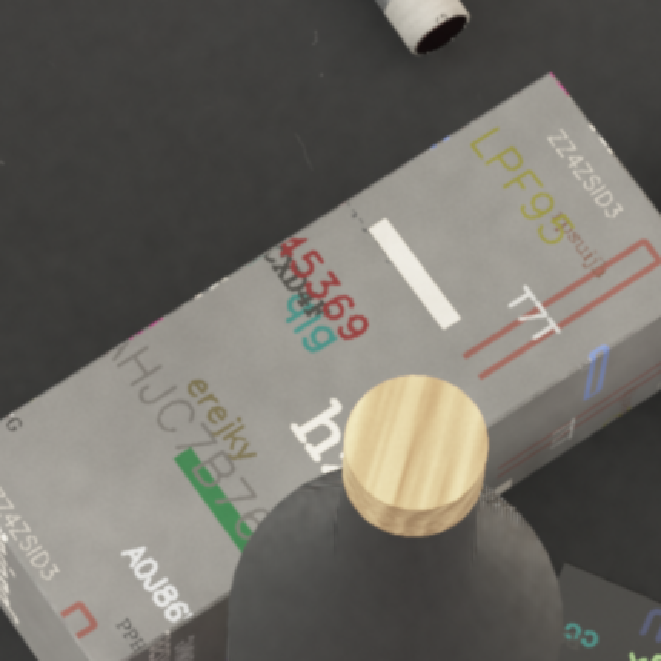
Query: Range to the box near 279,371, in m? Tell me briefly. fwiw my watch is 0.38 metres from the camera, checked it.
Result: Close to 1.53 metres.
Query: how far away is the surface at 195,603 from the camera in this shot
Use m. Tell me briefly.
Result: Depth: 1.51 metres.
